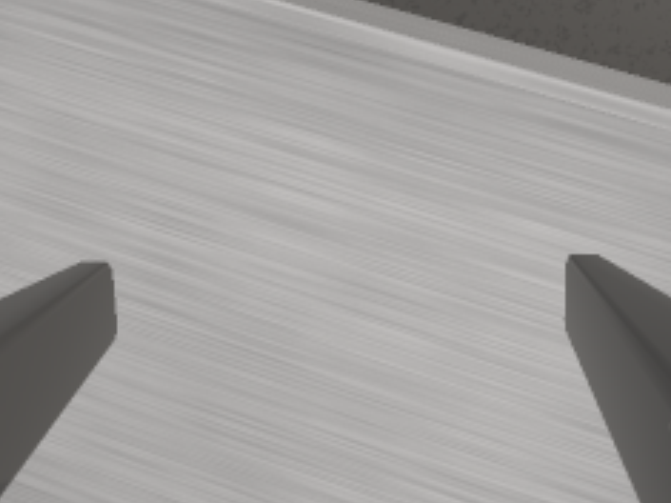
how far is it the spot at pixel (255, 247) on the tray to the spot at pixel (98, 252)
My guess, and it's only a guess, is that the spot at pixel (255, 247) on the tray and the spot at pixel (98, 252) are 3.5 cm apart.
My estimate is 4.1 cm.
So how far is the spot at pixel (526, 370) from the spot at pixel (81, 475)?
12.3 cm or so.
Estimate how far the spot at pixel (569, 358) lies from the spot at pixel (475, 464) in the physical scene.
Approximately 3.6 cm.
